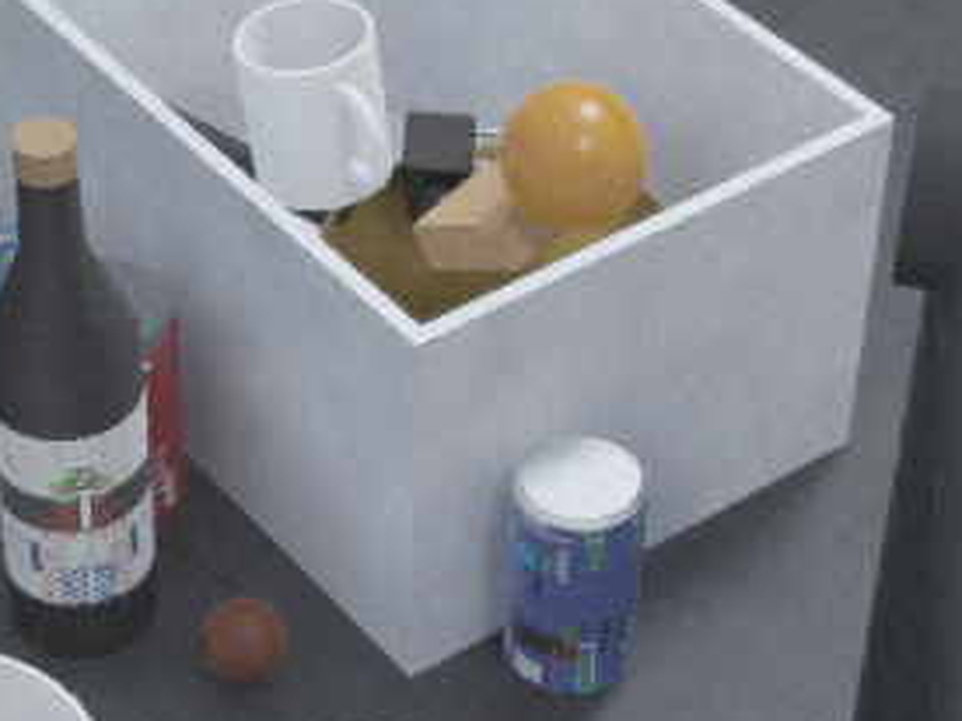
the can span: 0.13 meters
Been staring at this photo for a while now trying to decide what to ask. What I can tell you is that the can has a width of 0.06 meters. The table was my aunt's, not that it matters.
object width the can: 0.06 meters
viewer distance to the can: 1.34 meters
